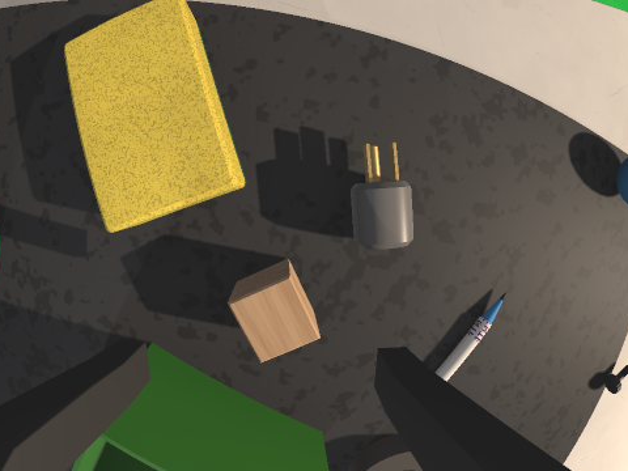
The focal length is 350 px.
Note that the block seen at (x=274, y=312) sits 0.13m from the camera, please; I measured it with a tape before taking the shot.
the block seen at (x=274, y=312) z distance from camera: 0.13m.
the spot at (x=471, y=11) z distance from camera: 0.153m.
